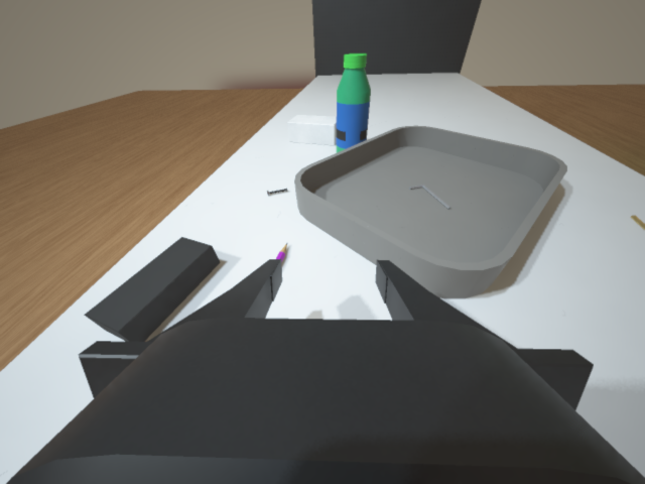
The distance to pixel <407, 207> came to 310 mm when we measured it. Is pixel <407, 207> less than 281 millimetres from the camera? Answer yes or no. no
